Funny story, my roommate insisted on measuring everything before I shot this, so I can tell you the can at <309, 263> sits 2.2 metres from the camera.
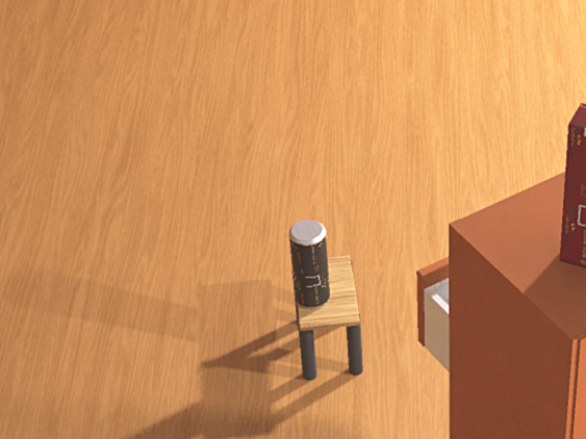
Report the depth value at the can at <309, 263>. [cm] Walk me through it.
Distance from the camera = 220.0 cm (your figure)
No estimate is needed, so the answer is 220.0 cm.
